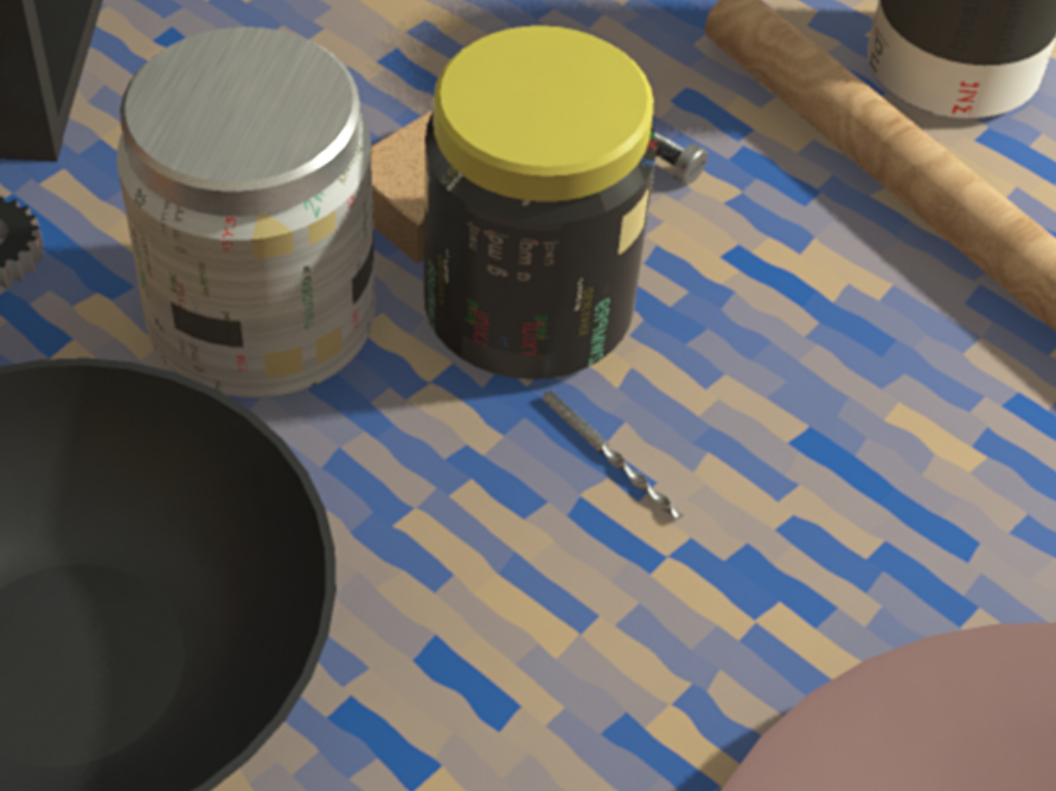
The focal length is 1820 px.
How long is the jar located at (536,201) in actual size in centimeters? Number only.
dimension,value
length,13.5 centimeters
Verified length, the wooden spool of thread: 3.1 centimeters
13.5

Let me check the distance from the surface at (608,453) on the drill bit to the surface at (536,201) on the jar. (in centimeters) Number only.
10.9

